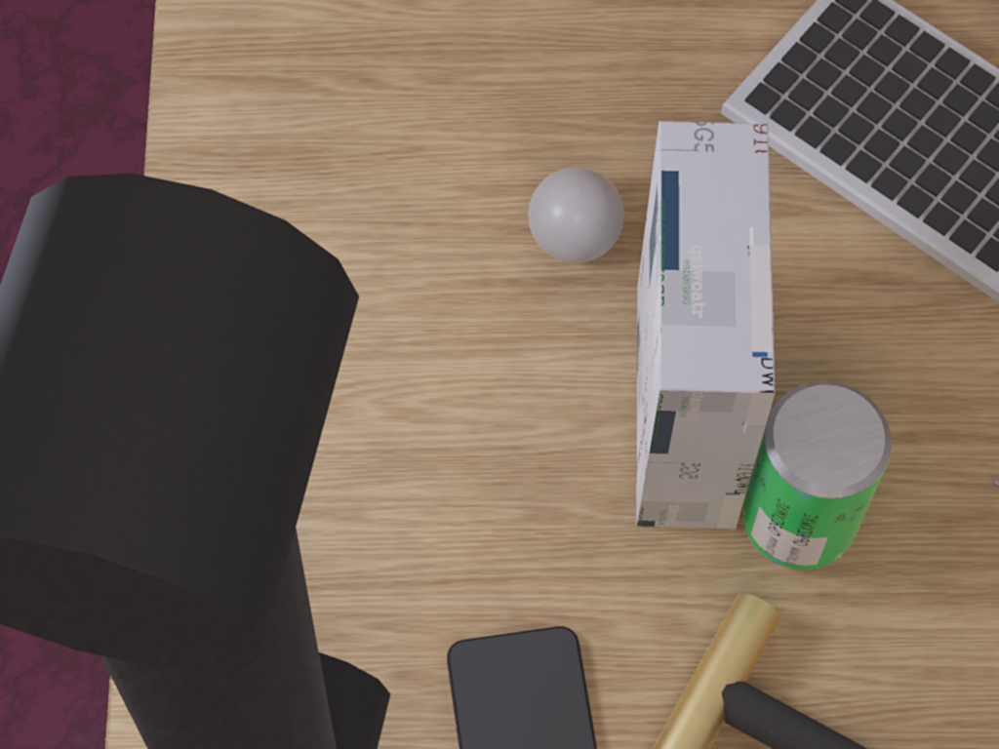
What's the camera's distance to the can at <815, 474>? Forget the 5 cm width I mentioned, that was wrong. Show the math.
Physical span ~ 6.3 cm
Edges: (756, 458), (873, 493)
Span in the image = sqrt((873 - 756)**2 + (493 - 458)**2) = 122 px
Focal length ~ 2150 px
Depth = focal length * physical span / span in the image = 2150 * 6.3 / 122 = 111.0 cm
